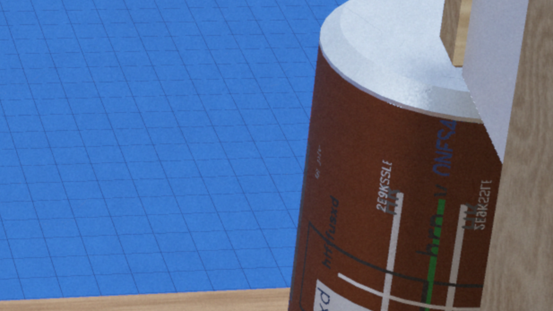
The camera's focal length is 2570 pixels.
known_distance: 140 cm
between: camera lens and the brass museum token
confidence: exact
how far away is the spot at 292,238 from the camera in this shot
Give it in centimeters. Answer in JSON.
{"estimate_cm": 232.4}
